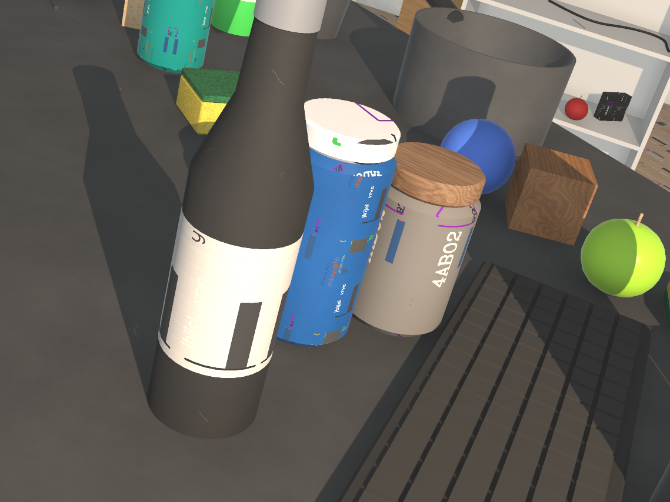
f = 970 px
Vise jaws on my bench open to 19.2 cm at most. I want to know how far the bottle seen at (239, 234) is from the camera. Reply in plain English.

About 44.1 cm from the camera.

